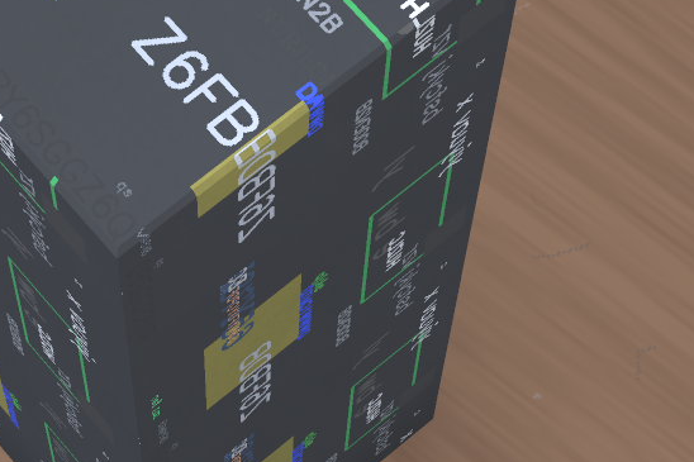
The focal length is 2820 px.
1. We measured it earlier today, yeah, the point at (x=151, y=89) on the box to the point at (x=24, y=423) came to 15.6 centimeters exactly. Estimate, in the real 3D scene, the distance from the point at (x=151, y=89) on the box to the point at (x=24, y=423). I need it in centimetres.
As the crow flies, the point at (x=151, y=89) on the box to the point at (x=24, y=423) is 15.6 centimeters.
